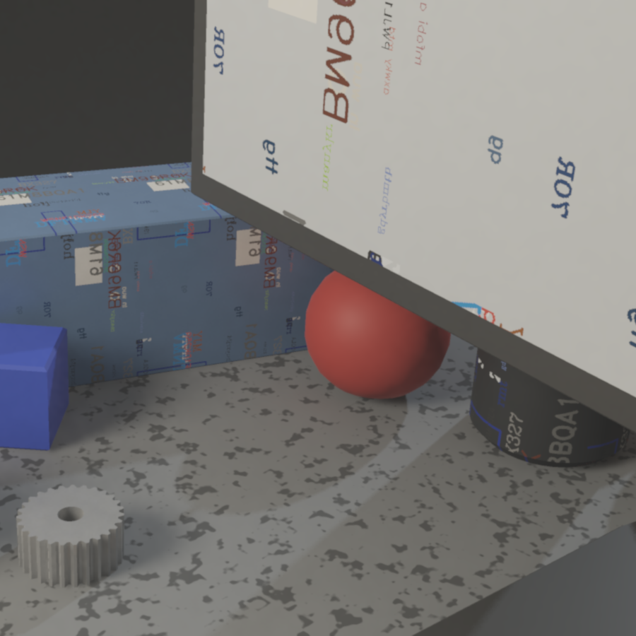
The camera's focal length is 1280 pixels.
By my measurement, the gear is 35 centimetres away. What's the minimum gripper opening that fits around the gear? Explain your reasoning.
Distance from the camera = 35.0 cm, as given
Opposite edges: (17, 538), (123, 533)
Size in pixels = sqrt((123 - 17)^2 + (538 - 533)^2) = 106 px
Real size = distance from the camera * size in pixels / focal length = 35.0 * 106 / 1280 = 2.9 cm
